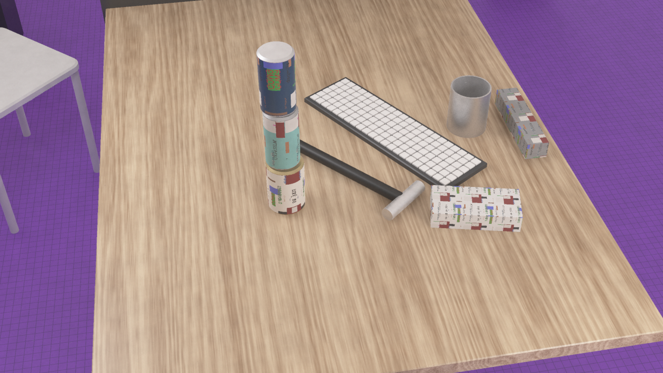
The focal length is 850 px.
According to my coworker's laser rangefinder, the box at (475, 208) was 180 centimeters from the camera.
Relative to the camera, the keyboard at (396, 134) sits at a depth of 204 centimeters.
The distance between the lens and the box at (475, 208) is 180 centimeters.
